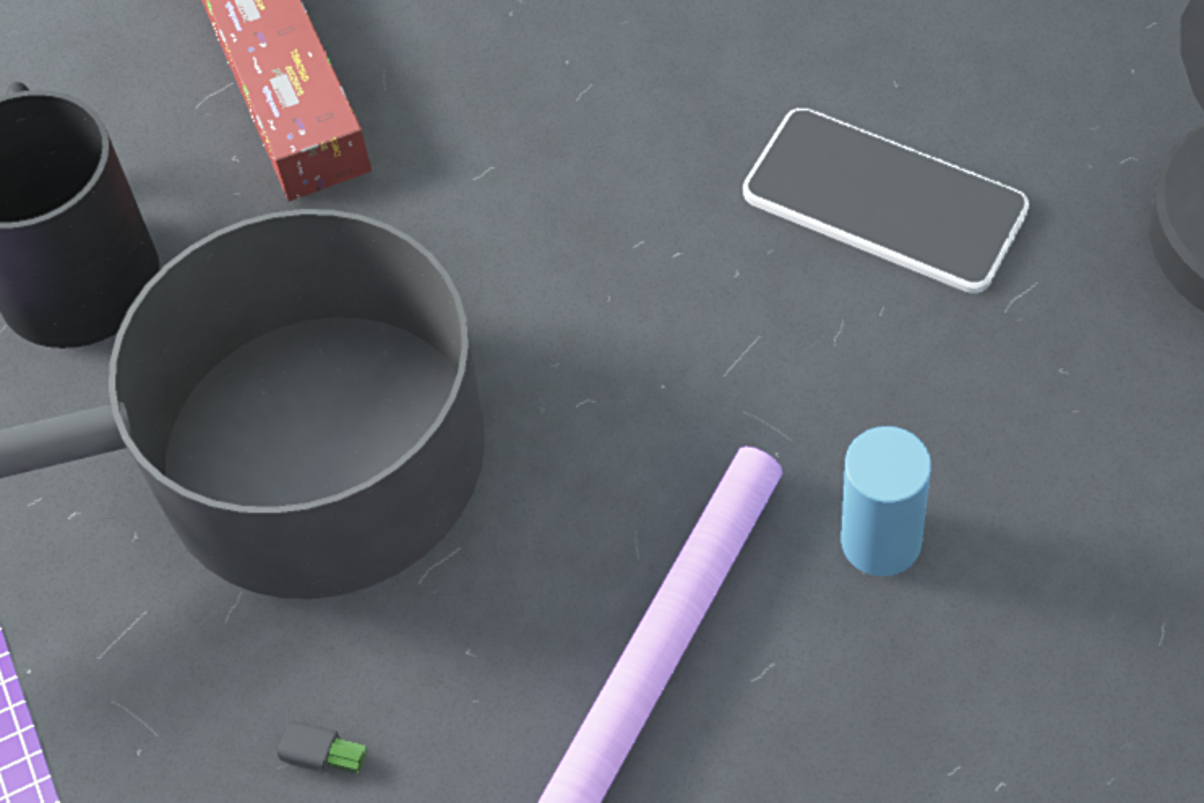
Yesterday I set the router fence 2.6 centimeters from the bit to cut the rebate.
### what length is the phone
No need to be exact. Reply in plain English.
15 centimeters end to end.

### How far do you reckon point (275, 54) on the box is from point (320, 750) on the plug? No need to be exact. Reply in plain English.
It's about 40 centimeters.

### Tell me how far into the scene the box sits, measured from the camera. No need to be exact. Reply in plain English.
The camera is 119 centimeters from the box.

